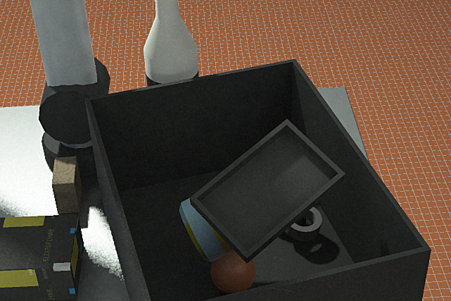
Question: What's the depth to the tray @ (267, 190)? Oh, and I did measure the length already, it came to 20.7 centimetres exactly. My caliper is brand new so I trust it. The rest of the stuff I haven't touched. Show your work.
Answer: True size = 20.7 cm (your figure)
Edge pixels: (217, 231), (316, 146)
Size in pixels = √((316 - 217)² + (231 - 146)²) = 130 px
Focal length ≈ 810 px
Distance = focal length · true size / size in pixels = 810 · 20.7 / 130 = 129.0 cm
